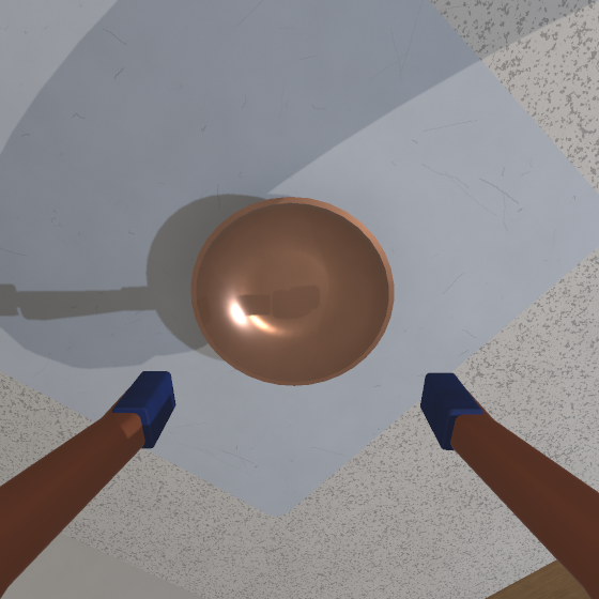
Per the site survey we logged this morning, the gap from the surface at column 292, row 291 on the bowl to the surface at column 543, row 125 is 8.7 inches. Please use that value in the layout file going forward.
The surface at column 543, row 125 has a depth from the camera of 9.3 inches.
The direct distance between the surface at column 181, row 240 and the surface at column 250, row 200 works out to 2.6 inches.
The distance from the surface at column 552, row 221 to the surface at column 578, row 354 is 5.4 inches.
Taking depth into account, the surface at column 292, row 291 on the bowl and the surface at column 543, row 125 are 8.7 inches apart.
